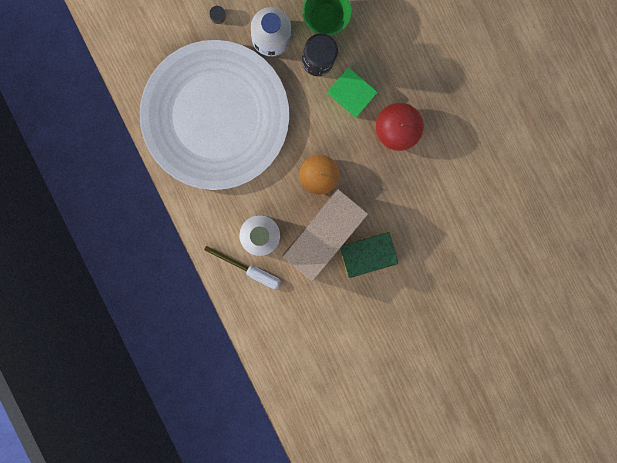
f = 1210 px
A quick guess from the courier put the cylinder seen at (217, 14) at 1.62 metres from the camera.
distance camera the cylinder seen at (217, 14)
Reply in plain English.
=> Roughly 1.98 metres from the viewpoint.
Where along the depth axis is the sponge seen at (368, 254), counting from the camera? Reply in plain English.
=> Approximately 1.99 metres.
